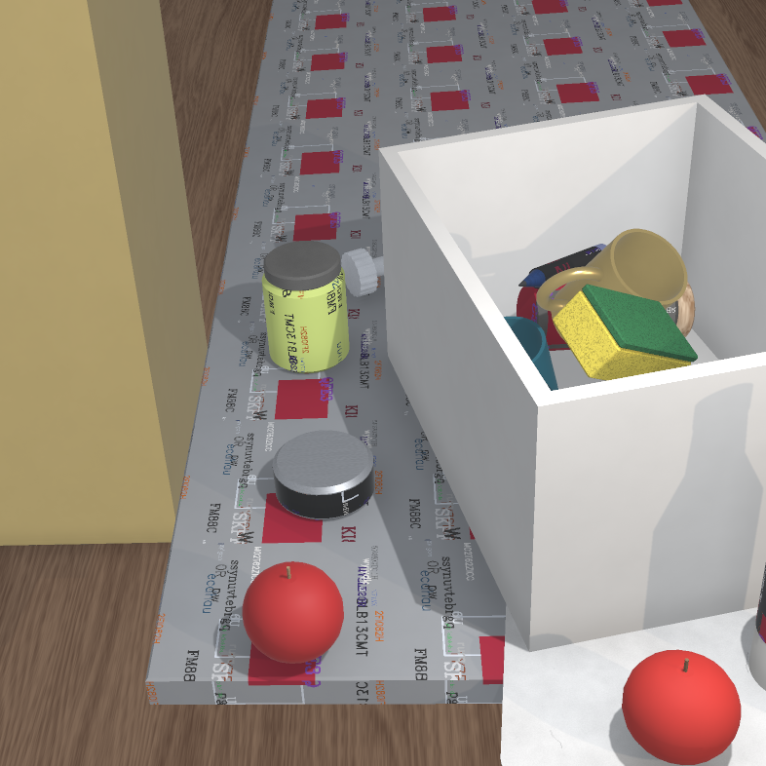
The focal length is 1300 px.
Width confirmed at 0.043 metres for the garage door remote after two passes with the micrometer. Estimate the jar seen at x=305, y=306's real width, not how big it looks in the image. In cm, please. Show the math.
Depth ≈ 122.2 cm
Endpoints: (265, 309), (346, 304)
Apparent span = √((346 − 265)² + (309 − 304)²) = 81 px
Real span = depth × apparent span / focal length = 122.2 × 81 / 1300 = 7.6 cm
